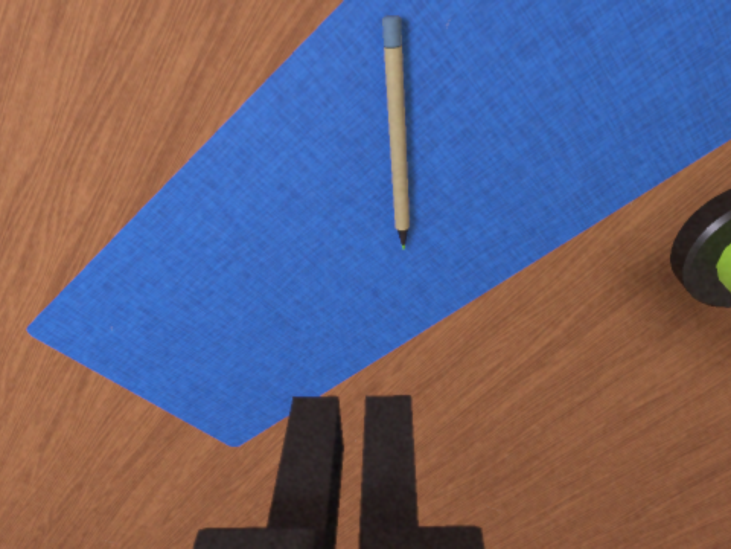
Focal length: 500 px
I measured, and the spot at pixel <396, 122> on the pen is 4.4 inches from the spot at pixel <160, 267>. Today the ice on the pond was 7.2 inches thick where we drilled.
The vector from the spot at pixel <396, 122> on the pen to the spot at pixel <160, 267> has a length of 4.4 inches.
